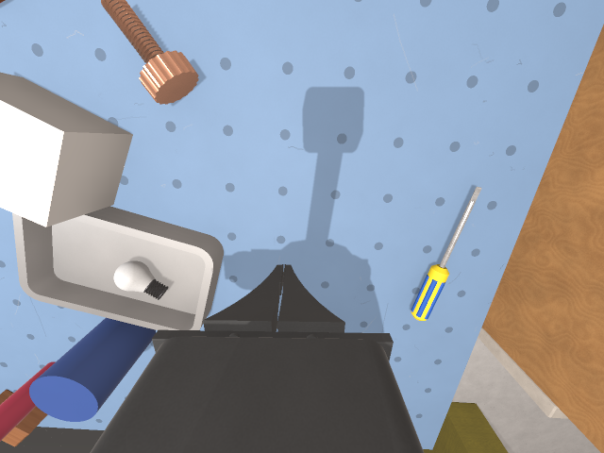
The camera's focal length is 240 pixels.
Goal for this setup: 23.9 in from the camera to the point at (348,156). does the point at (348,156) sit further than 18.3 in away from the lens no
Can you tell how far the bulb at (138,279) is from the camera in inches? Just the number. 6.8
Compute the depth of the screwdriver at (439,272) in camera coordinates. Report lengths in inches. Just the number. 7
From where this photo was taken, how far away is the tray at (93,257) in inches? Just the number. 7.4
